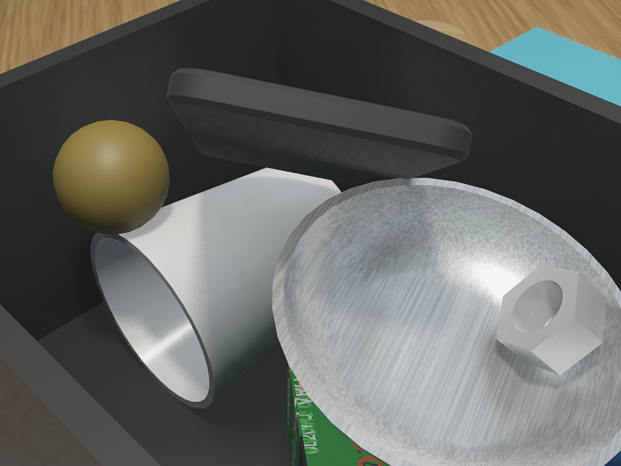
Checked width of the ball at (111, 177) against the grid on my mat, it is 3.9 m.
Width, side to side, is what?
I think there's been a mix-up: it looks like 3.9 cm, not 3.9 m.
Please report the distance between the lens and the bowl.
It's roughly 26.8 cm from the lens.
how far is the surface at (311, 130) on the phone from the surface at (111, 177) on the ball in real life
Roughly 11.9 cm in a straight line.
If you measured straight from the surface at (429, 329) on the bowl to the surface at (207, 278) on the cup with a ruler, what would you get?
It comes to 8.8 cm.
